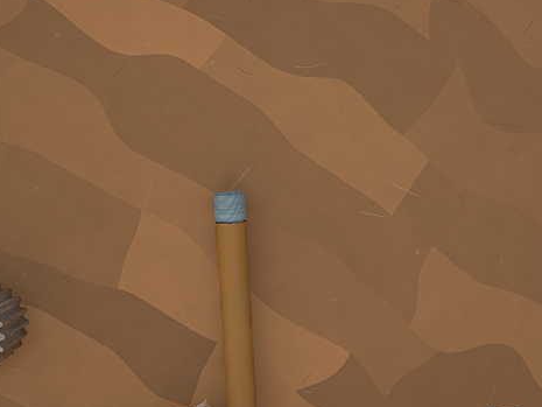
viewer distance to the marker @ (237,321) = 22.1 centimeters
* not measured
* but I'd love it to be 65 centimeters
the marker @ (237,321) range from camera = 22.1 centimeters
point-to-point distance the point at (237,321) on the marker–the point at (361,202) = 7.5 centimeters
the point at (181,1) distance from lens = 22.2 centimeters
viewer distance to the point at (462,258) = 22.6 centimeters
